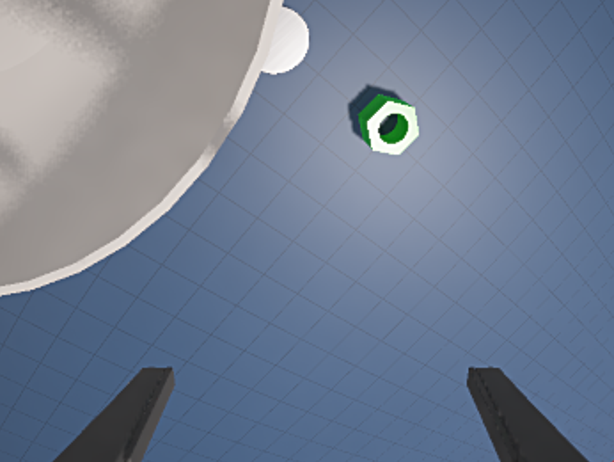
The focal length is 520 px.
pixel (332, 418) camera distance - 28 cm
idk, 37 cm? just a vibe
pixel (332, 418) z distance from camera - 28 cm
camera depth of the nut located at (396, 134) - 19 cm
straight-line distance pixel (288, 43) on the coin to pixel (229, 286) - 10 cm
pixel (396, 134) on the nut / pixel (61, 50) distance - 13 cm
